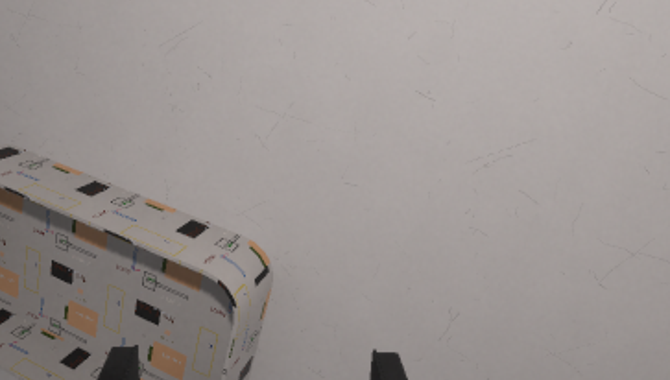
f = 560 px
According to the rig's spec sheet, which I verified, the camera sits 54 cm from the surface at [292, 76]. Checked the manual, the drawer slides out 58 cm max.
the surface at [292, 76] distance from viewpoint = 54 cm.
